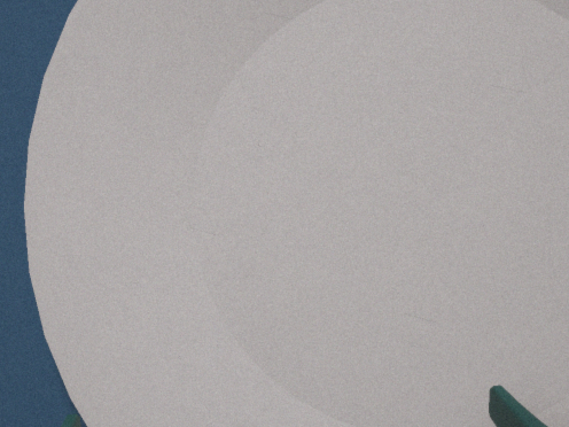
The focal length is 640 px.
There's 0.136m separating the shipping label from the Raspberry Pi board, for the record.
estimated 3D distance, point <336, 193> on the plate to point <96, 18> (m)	0.093
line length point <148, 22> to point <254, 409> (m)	0.126
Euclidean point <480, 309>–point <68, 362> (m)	0.128
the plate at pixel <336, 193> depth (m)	0.2
